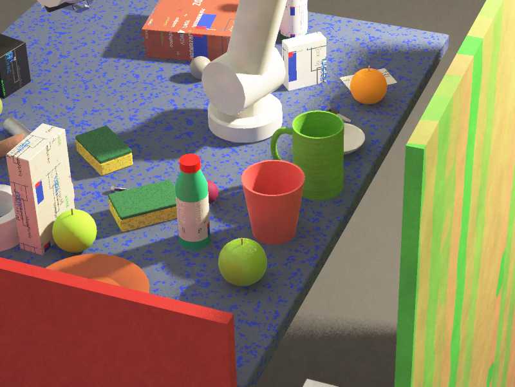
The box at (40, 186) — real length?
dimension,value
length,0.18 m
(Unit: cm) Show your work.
Real size = 18.0 cm, as given
So the length is 18.0 cm.
